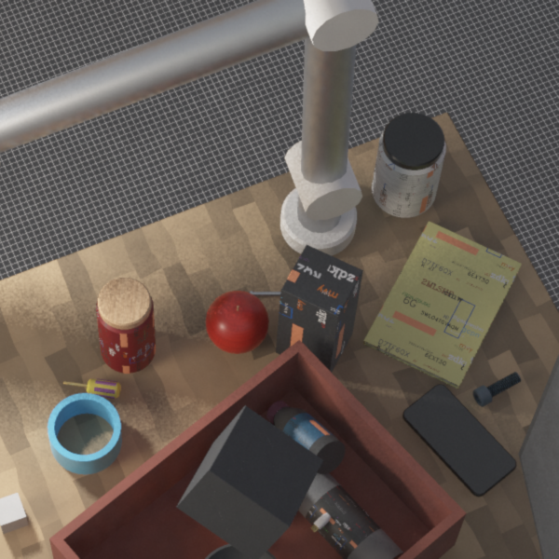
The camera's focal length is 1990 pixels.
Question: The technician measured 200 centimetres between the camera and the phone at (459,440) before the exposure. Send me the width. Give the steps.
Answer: Distance ≈ 200.0 cm (your figure)
Endpoints: (440, 458), (478, 422)
Size in pixels = √((478 - 440)² + (458 - 422)²) = 52 px
Real size = distance × size in pixels / focal length = 200.0 × 52 / 1990 = 5.2 cm
